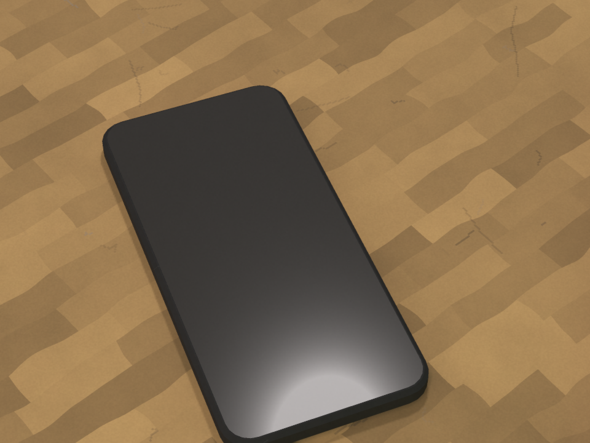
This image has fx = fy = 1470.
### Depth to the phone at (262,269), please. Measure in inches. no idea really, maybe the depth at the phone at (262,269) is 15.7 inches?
19.6

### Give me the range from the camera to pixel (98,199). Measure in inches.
20.8

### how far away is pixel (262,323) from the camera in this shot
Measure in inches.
19

